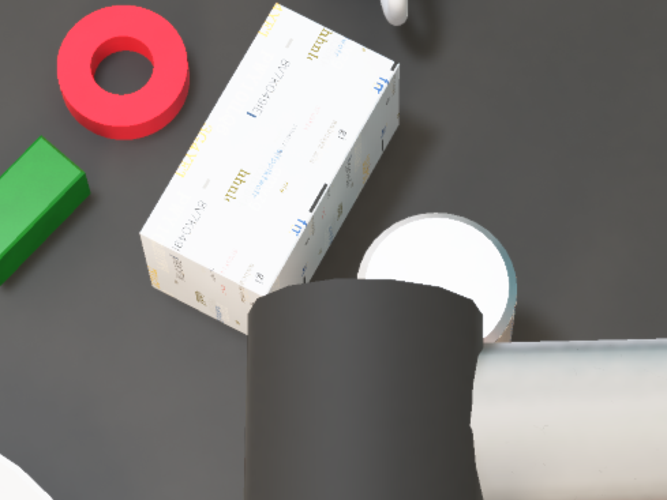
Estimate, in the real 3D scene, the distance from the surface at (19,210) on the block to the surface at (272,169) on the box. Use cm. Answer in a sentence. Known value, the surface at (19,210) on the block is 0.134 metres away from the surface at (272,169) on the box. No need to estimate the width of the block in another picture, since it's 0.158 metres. From the surface at (19,210) on the block to the surface at (272,169) on the box it is 13.4 centimeters.
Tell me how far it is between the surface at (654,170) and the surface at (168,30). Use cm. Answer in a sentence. From the surface at (654,170) to the surface at (168,30) it is 25.4 centimeters.
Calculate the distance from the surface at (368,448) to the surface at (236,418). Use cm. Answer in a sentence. Going straight from the surface at (368,448) to the surface at (236,418) covers 69.3 centimeters.
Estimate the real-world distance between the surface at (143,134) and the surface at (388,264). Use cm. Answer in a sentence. The straight-line distance between the surface at (143,134) and the surface at (388,264) is 19.3 centimeters.
